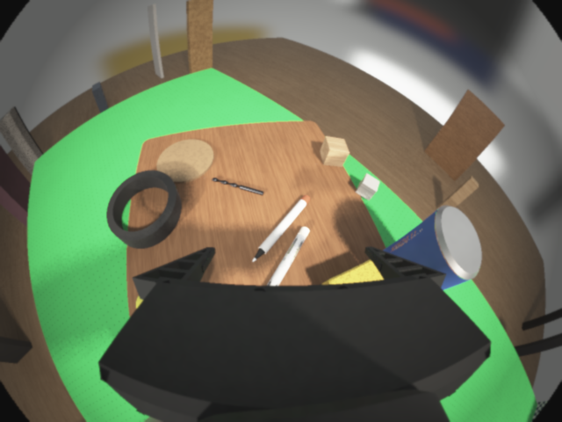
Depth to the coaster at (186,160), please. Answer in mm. Close to 260 millimetres.
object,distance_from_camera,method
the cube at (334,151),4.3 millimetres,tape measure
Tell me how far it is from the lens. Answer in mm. That 4.3 millimetres doesn't fit this picture. I'd estimate 274 millimetres.
